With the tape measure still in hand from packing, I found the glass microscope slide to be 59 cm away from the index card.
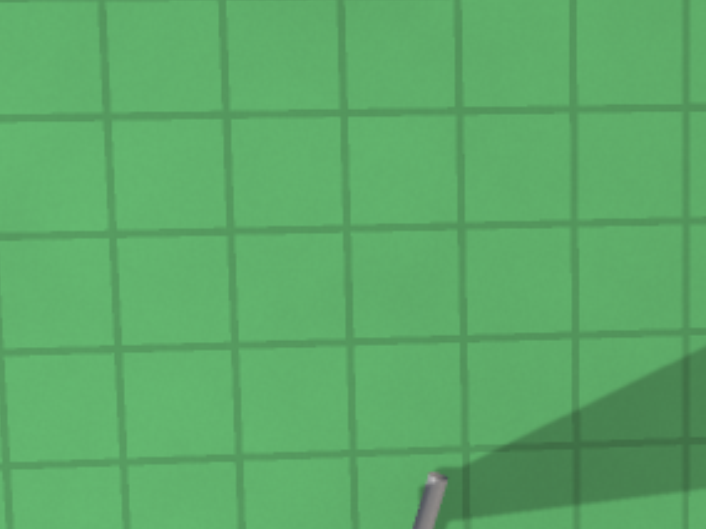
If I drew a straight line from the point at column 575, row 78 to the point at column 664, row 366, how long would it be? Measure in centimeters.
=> 5
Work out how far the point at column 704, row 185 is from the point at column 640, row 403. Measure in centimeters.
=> 3.8
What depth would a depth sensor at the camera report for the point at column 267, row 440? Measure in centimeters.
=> 15.4
